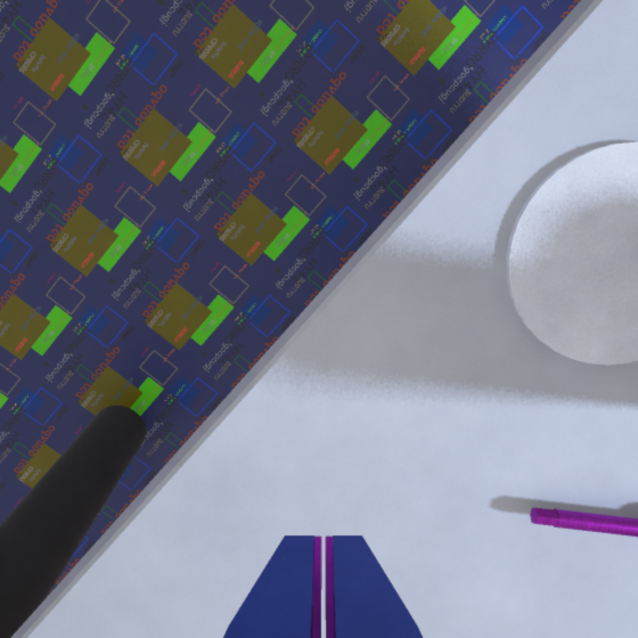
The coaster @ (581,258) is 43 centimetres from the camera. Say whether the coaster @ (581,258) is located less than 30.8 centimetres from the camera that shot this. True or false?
False.
